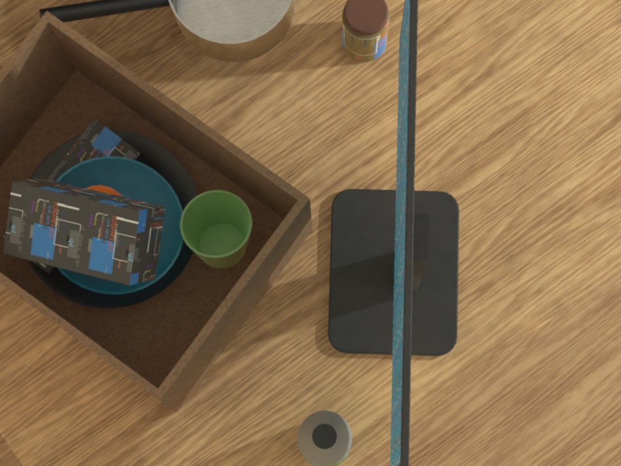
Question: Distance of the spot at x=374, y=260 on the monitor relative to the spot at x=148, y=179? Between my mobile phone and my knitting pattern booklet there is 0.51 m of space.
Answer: 0.32 m.

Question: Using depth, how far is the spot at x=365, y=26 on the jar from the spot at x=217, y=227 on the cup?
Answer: 0.32 m.

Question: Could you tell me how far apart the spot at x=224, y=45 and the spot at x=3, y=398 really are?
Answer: 0.55 m.

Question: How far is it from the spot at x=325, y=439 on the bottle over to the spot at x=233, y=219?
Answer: 0.33 m.

